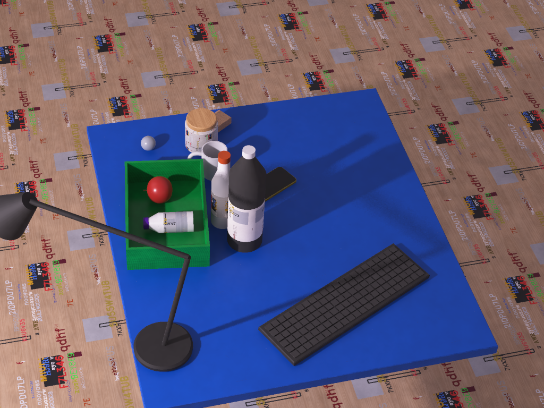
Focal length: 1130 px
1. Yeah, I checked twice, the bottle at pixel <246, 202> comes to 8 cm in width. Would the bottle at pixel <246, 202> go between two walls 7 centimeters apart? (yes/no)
No.
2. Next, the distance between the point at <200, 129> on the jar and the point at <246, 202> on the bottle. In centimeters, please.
Straight line: 34 centimeters.
